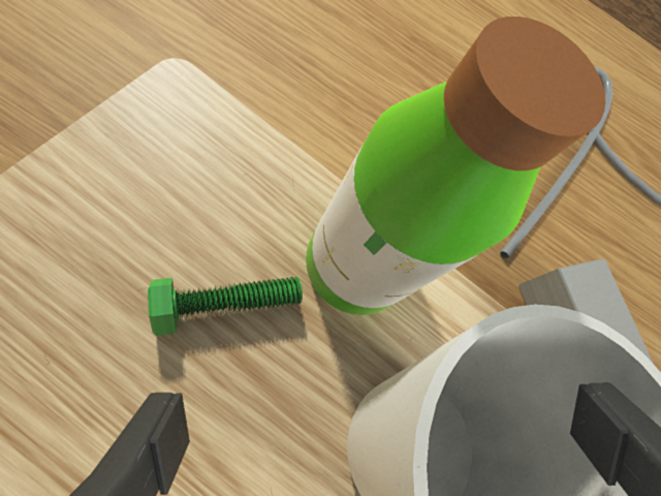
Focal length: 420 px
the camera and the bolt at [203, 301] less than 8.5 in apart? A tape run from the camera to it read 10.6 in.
No.
